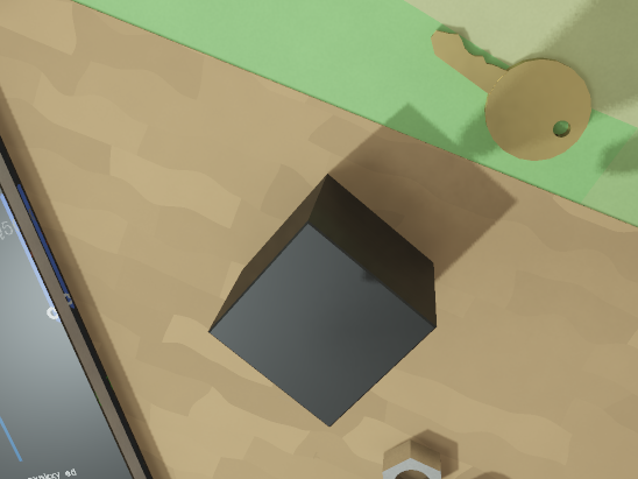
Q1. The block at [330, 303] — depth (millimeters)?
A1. It's 158 millimetres away.

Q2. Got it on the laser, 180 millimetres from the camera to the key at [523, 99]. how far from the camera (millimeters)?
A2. 180 millimetres.

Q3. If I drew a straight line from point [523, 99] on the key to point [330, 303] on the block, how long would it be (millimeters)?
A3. Straight line: 69 millimetres.

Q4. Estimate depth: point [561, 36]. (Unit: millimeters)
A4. The depth is 177 millimetres.

